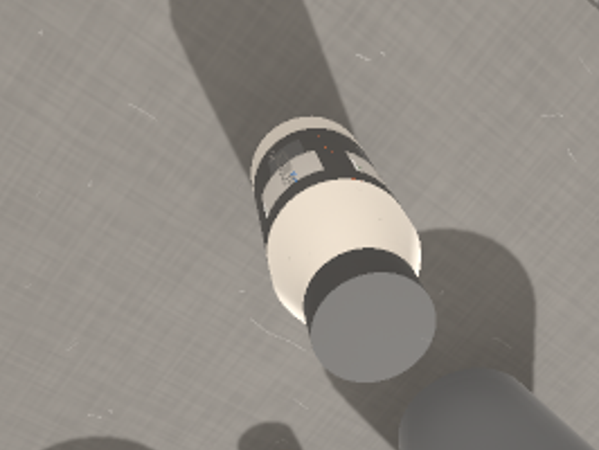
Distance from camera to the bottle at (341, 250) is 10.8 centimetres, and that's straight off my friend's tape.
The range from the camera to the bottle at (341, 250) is 10.8 centimetres.
